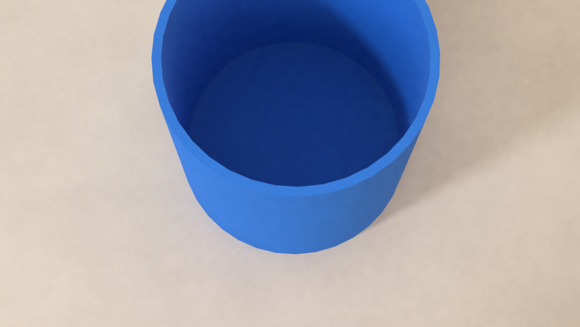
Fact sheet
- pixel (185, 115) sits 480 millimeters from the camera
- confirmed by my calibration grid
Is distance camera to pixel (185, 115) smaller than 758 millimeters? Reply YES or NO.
YES.
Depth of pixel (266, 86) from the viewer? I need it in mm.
Roughly 505 millimeters.
